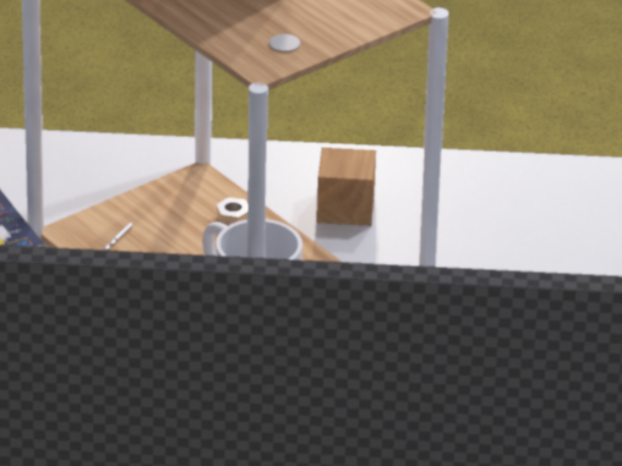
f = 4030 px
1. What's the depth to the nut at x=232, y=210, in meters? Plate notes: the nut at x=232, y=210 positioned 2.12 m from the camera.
No need to estimate: it's 2.12 m.
